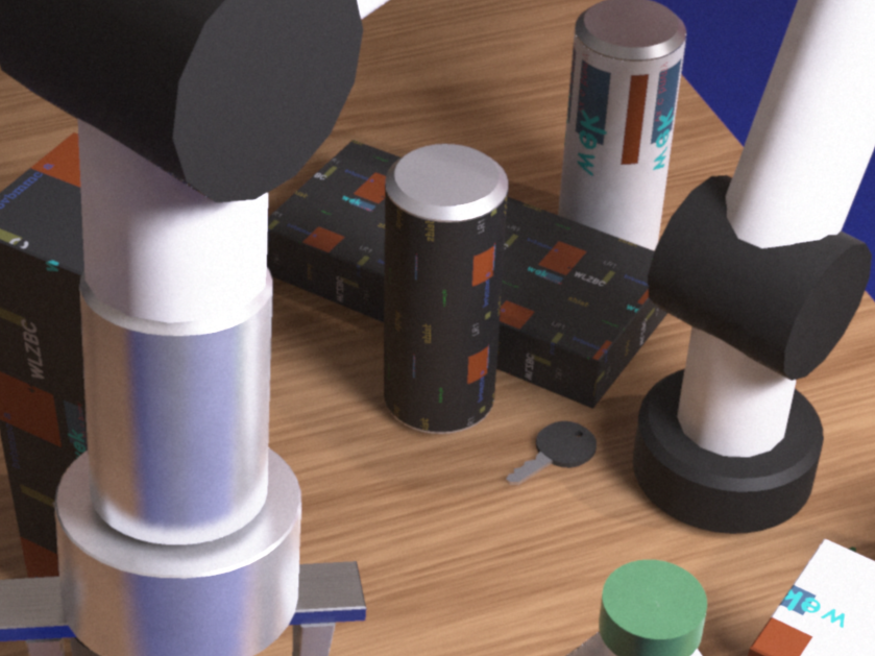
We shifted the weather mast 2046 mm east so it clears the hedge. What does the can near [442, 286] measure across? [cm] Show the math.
Depth ≈ 81.5 cm
Opposite edges: (384, 288), (501, 289)
Apparent span = √((501 − 384)² + (289 − 288)²) = 117 px
Focal length ≈ 1840 px
True span = depth × apparent span ÷ focal length = 81.5 × 117 ÷ 1840 = 5.2 cm
